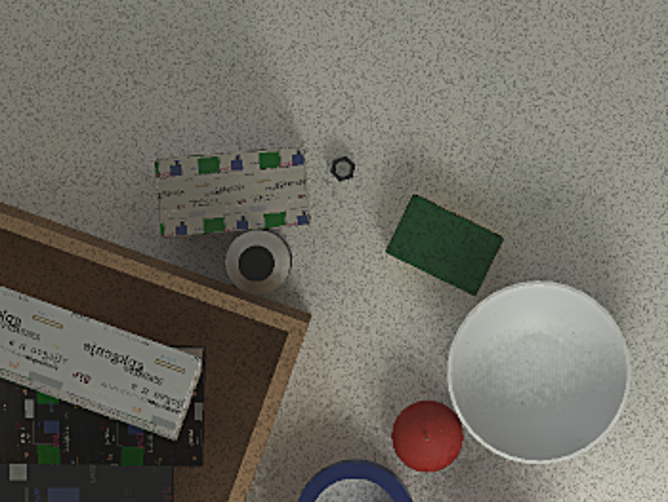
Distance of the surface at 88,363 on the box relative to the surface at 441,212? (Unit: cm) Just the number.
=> 35
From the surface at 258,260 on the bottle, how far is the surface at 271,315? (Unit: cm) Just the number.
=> 7
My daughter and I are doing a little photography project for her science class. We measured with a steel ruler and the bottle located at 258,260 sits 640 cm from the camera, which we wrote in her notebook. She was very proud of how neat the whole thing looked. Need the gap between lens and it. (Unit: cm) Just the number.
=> 640
